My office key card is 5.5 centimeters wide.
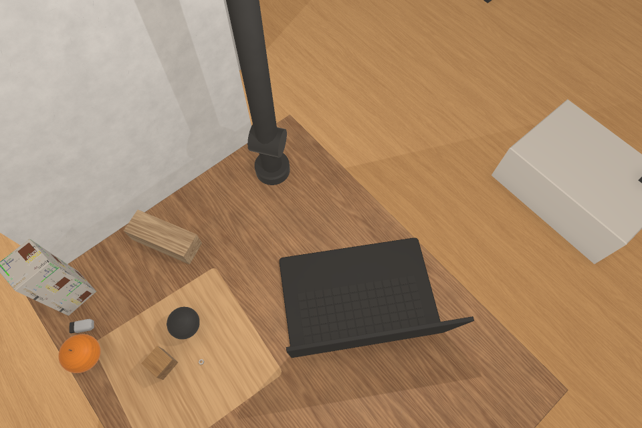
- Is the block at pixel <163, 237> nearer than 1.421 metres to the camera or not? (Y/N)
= Y
